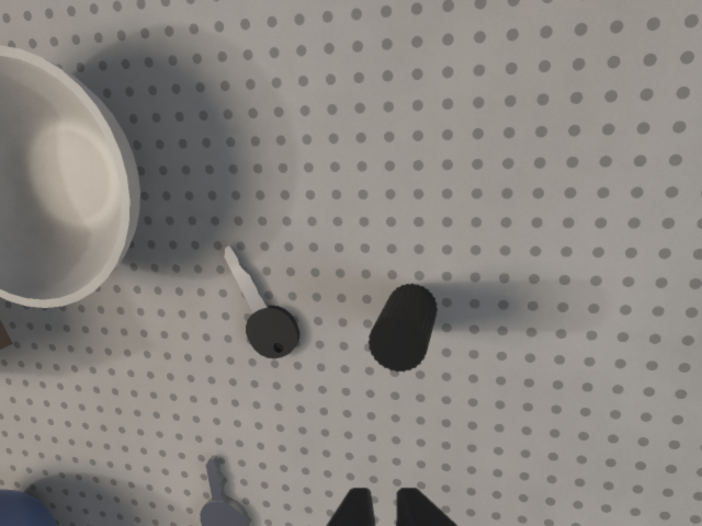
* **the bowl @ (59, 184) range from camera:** 20.2 centimeters
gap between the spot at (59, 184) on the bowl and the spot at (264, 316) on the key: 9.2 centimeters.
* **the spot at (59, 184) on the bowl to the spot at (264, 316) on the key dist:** 9.2 centimeters
